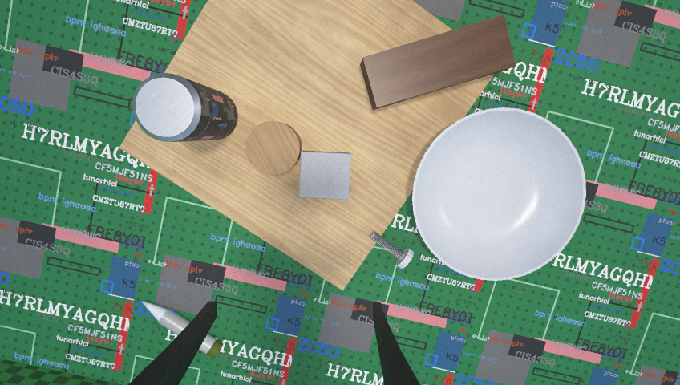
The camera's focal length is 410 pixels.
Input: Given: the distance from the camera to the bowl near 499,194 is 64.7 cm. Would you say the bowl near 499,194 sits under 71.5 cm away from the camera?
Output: Yes
